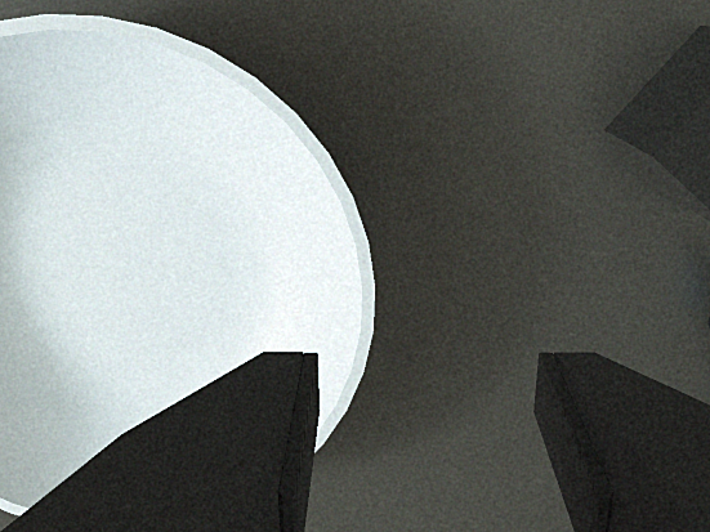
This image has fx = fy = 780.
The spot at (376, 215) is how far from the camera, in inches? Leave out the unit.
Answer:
8
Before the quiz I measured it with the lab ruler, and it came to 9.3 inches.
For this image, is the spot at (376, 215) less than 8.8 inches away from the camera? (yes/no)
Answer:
no
